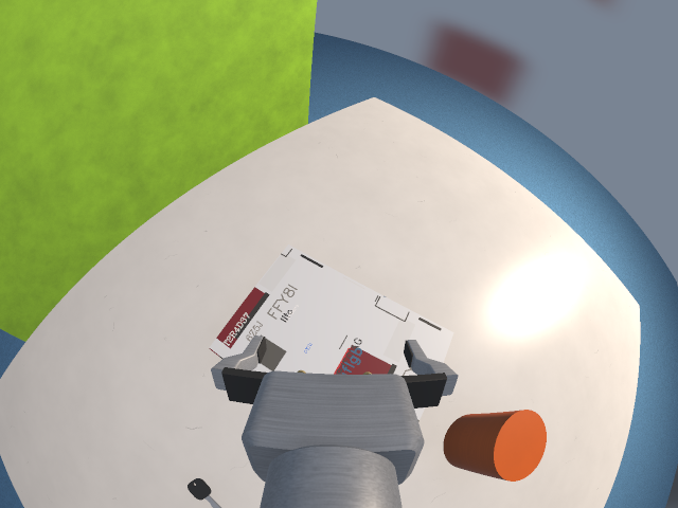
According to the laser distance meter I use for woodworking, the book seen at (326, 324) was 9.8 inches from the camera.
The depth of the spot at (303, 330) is 9.6 inches.
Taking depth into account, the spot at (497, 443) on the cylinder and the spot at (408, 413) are 4.9 inches apart.
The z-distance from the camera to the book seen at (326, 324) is 9.8 inches.
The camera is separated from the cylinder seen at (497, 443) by 5.5 inches.
